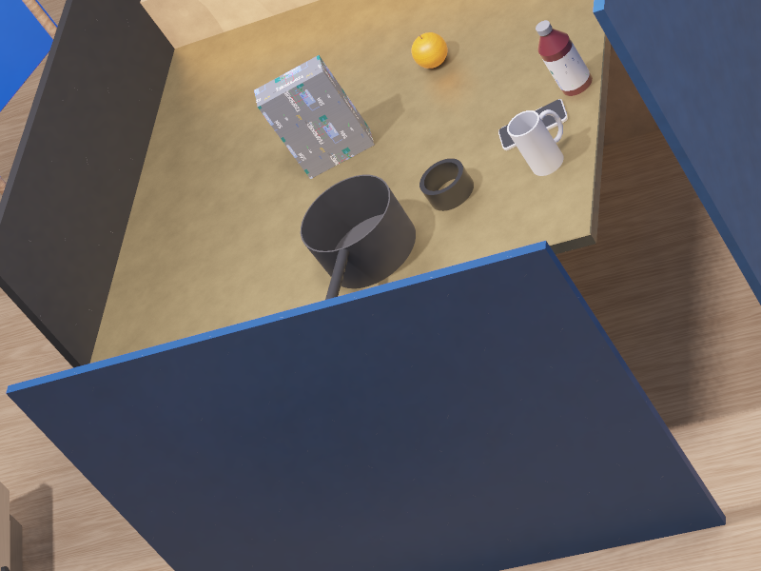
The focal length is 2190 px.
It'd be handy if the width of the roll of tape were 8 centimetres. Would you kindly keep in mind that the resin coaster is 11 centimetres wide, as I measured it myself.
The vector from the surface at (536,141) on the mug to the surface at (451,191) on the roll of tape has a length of 21 centimetres.
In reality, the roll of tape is 9 centimetres wide.
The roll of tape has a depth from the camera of 429 centimetres.
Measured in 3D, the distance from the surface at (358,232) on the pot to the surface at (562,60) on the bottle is 53 centimetres.
